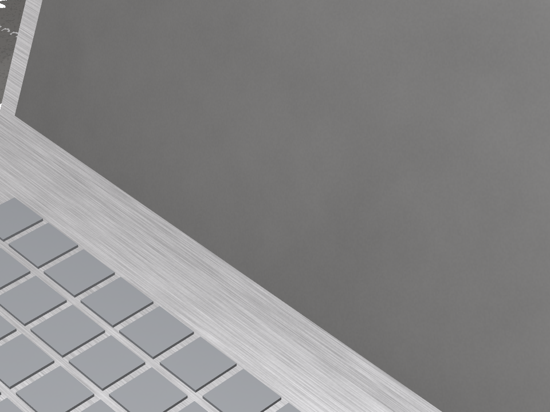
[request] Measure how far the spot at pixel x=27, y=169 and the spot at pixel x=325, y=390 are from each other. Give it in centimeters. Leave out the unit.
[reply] 14.7
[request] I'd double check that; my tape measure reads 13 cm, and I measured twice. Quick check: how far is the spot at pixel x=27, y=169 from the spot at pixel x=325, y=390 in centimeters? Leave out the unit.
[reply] 13
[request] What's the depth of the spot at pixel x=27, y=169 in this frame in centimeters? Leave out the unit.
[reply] 44
